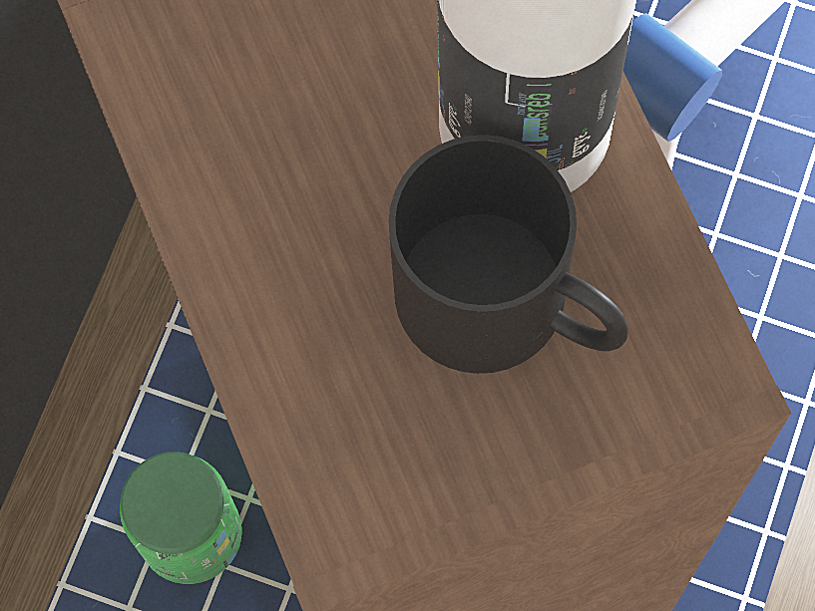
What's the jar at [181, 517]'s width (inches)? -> 3.2
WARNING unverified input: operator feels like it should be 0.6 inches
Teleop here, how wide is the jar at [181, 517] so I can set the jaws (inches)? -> 3.2
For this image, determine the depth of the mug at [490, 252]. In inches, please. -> 40.8
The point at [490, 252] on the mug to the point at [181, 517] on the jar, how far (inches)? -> 23.5
